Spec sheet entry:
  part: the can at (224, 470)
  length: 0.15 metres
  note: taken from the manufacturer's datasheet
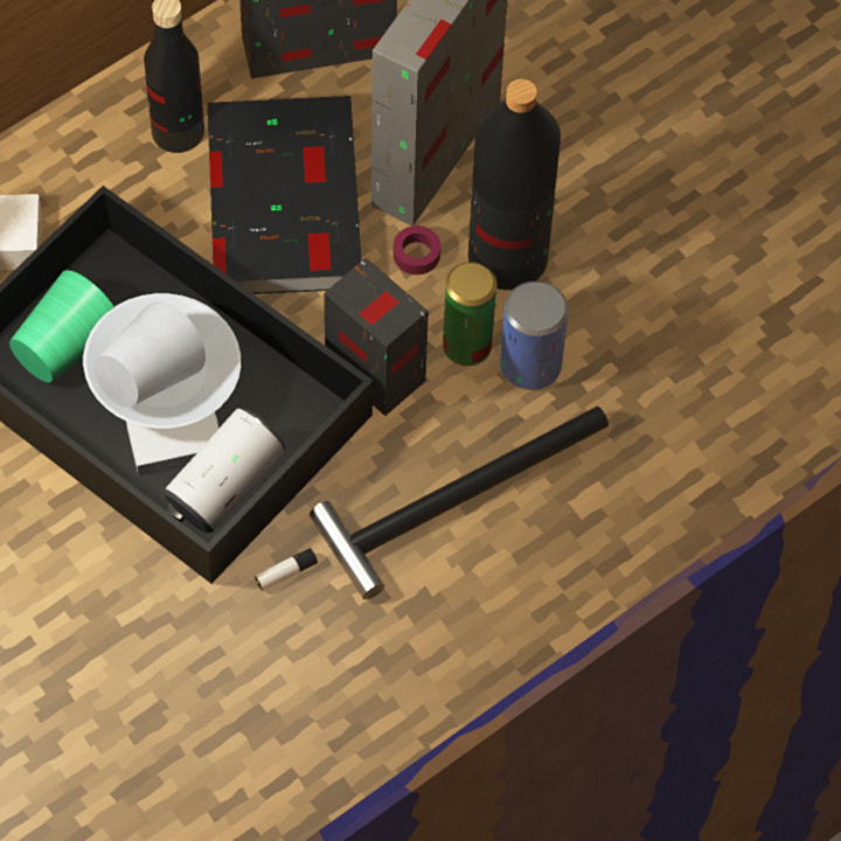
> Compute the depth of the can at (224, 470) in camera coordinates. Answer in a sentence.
The z-distance from the camera to the can at (224, 470) is 3.62 metres.
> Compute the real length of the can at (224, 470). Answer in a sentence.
The overall length of the can at (224, 470) works out to 0.15 metres.
